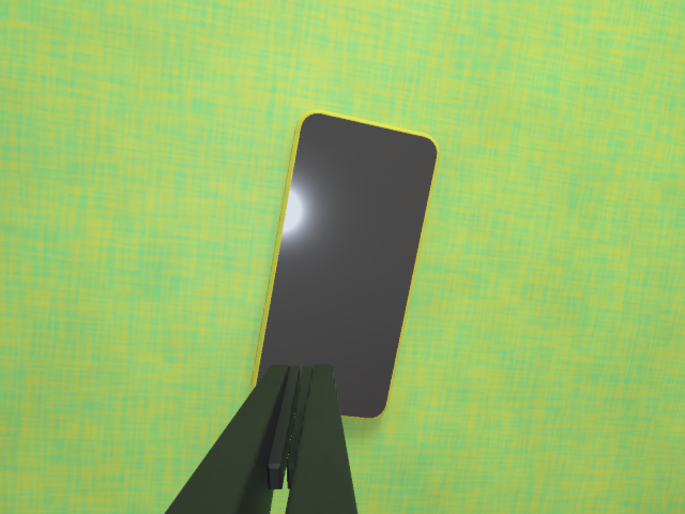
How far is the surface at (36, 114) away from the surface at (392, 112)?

155 mm

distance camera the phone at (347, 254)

221 mm

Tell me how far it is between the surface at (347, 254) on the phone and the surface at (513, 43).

131 mm

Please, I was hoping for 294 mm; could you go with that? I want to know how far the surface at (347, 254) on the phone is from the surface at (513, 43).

131 mm

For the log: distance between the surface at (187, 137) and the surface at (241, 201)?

36 mm

